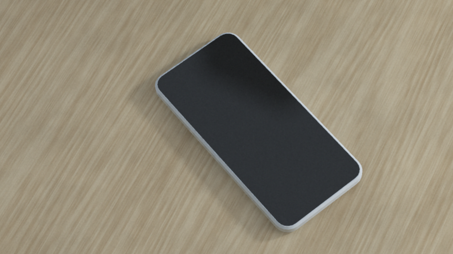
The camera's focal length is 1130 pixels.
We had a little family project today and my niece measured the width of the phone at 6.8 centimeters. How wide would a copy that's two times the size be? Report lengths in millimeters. 136 millimetres
